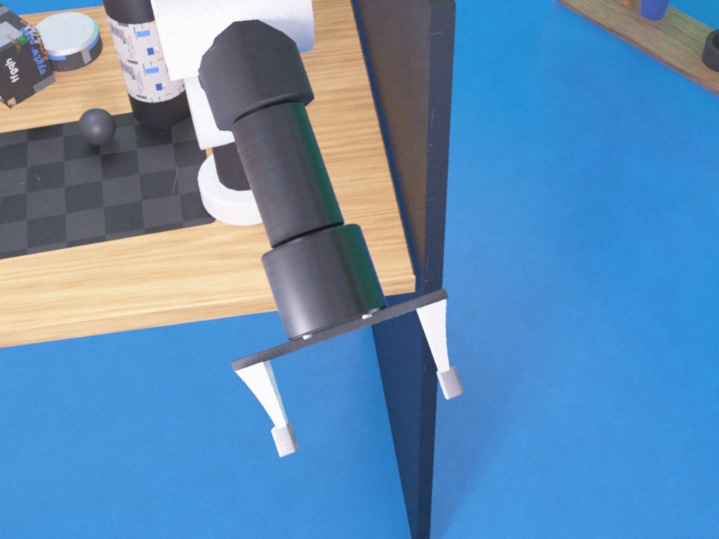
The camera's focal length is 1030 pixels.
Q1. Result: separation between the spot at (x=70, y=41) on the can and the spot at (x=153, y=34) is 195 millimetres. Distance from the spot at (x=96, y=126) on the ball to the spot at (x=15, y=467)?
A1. 759 millimetres.

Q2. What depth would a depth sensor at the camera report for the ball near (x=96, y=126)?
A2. 1111 millimetres.

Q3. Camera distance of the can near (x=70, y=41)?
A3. 1207 millimetres.

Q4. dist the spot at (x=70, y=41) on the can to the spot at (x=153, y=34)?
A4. 195 millimetres.

